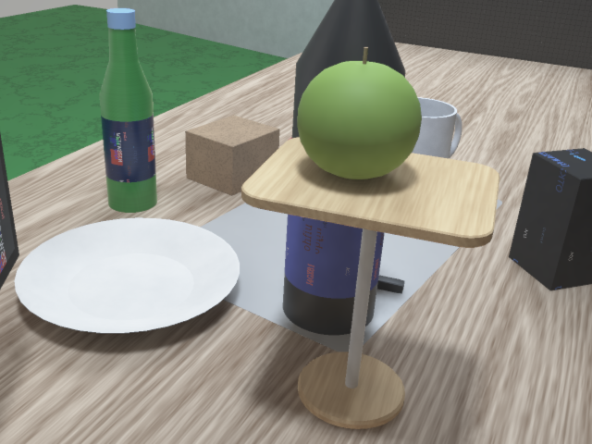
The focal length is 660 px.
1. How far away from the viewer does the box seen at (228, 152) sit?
Maybe 32.5 in.
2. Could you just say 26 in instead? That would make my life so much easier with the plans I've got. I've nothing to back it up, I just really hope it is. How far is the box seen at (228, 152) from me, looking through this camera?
About 32.5 in.
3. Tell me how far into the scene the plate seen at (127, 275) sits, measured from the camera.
I'd estimate 25.9 in.
